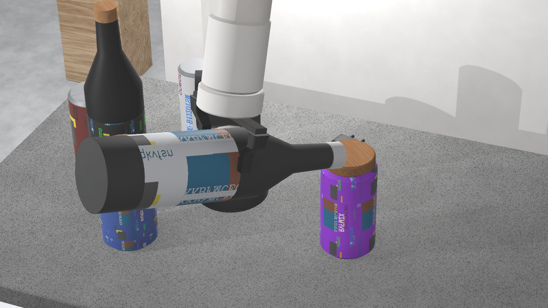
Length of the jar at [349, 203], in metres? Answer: 0.15 metres
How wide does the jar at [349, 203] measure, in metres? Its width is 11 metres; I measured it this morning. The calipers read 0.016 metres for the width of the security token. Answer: That 11 metres doesn't fit this picture. I'd estimate 0.07 metres.
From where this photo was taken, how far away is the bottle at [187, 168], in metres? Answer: 1.27 metres
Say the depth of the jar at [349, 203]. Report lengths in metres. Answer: 1.58 metres
